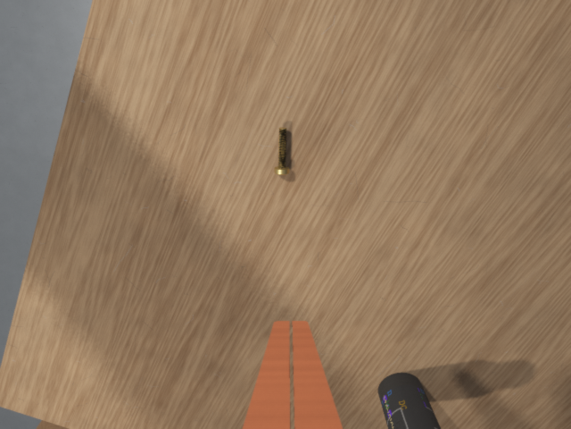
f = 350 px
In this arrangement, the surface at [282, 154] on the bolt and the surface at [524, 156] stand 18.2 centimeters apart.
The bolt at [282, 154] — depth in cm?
roughly 25.9 centimeters
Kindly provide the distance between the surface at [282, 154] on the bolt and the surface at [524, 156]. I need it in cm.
18.2 centimeters
